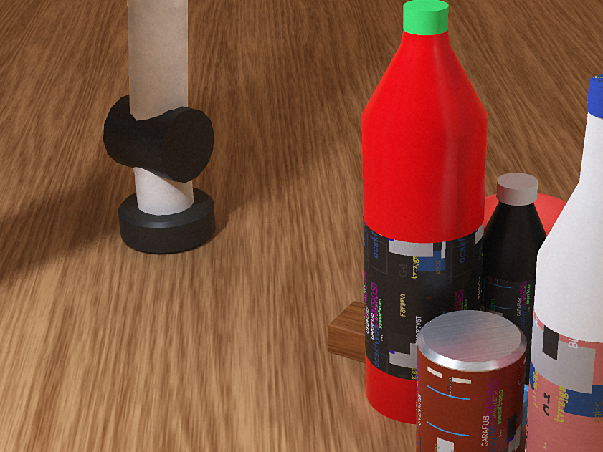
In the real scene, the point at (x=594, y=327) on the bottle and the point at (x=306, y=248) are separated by 48 centimetres, point to point.
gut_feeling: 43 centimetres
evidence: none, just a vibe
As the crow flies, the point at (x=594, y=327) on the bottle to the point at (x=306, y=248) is 48 centimetres.
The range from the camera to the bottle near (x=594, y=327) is 68 centimetres.
